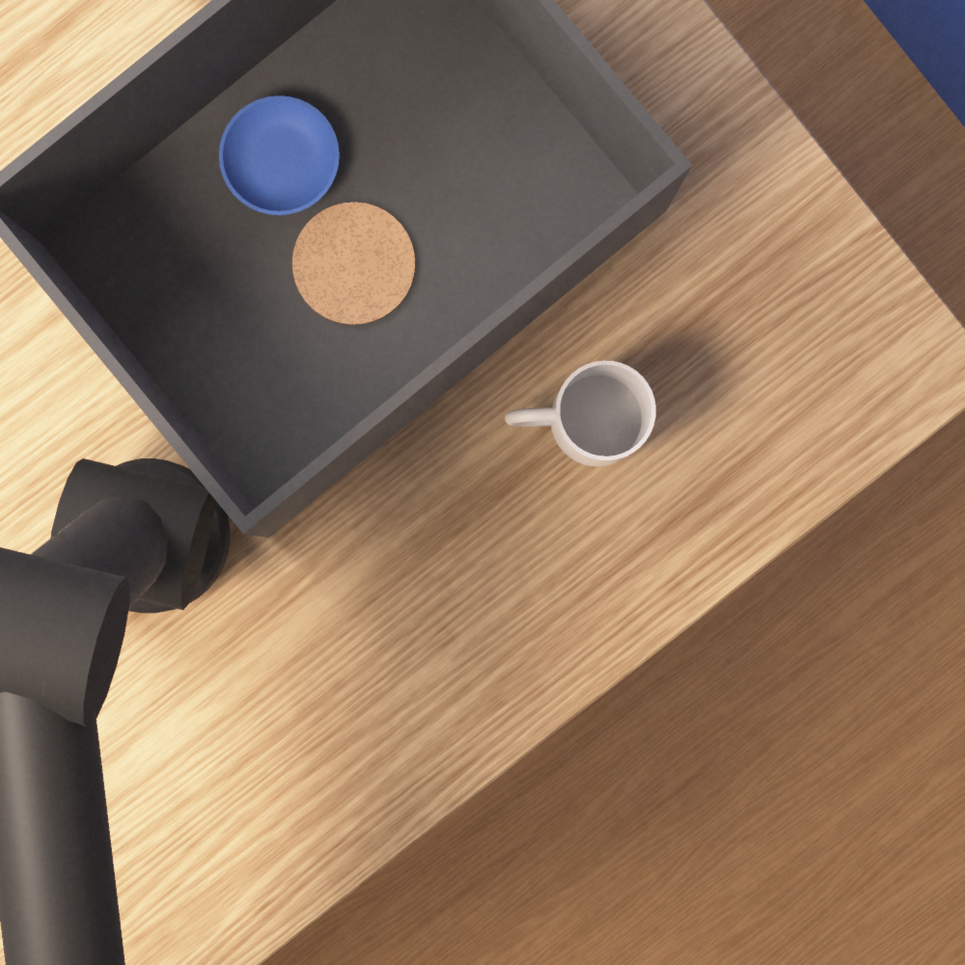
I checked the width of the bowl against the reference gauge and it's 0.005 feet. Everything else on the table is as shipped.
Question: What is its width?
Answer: It looks closer to 0.3 feet, so I'd double-check that 0.005 feet.

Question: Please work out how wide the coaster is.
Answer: It measures about 0.3 feet.

